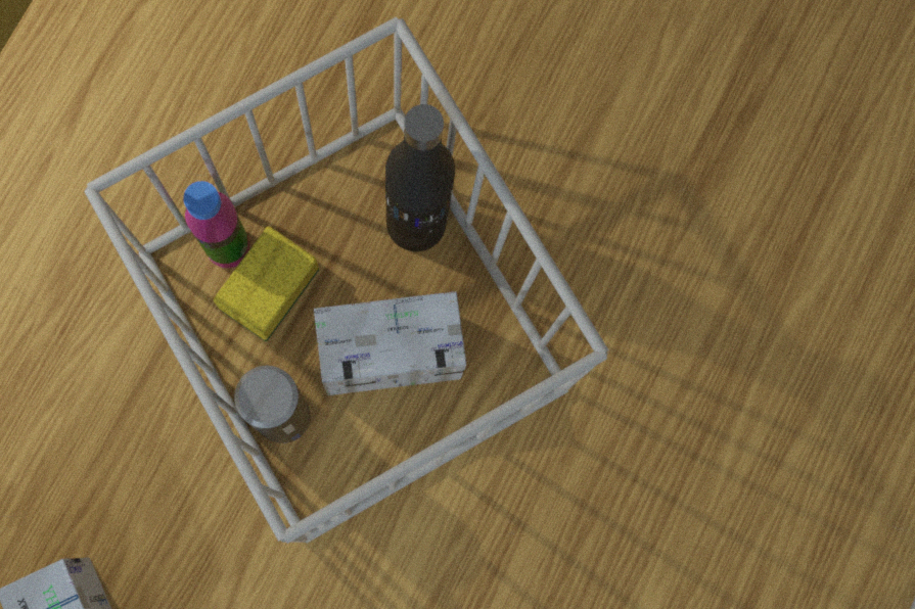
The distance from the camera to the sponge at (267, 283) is 913 mm.
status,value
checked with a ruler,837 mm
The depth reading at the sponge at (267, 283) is 837 mm.
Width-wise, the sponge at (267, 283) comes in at 58 mm.
